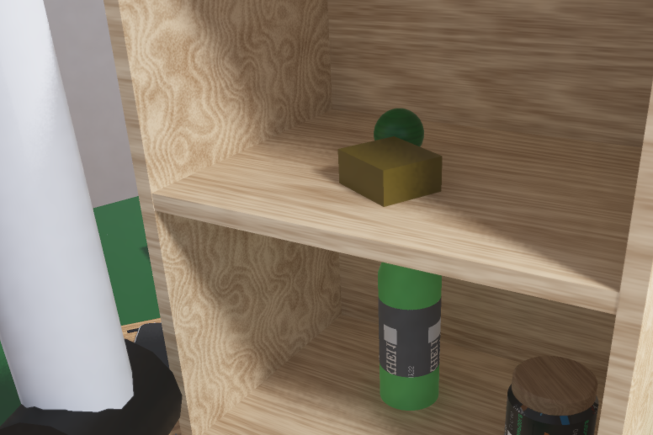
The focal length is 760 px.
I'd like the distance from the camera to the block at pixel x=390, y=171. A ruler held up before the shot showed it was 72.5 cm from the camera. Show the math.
Depth = 72.5 cm, as given
So the depth is 72.5 cm.
